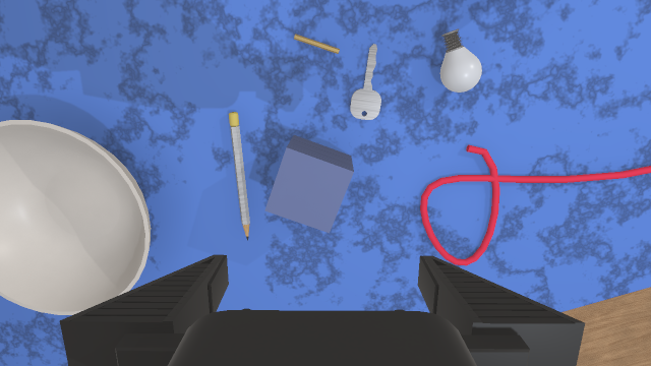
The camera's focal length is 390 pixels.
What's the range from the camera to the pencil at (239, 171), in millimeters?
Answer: 301 millimeters.
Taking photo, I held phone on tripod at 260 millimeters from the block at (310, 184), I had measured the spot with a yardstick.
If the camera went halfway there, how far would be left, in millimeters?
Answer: 130 millimeters.
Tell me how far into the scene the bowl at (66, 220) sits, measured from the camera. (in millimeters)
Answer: 319 millimeters.
